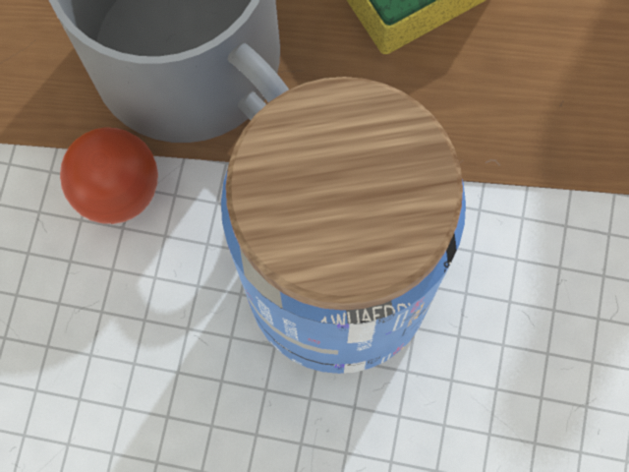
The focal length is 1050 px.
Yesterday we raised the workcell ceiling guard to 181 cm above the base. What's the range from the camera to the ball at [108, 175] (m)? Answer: 0.445 m
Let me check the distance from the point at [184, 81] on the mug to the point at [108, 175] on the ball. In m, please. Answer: 0.054 m
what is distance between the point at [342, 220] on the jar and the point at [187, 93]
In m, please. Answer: 0.137 m
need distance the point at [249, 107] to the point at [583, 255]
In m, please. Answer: 0.166 m
